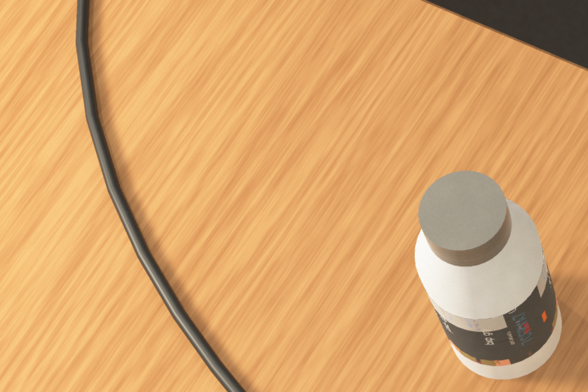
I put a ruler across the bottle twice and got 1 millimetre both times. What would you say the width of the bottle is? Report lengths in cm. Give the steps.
1 millimetre can't be right, so I'll go by the picture.
Distance ≈ 53.5 cm
Opposite edges: (427, 294), (544, 255)
Size in pixels = √((544 - 427)² + (294 - 255)²) = 123 px
Focal length ≈ 1530 px
Actual size = distance × size in pixels / focal length = 53.5 × 123 / 1530 = 4.3 cm
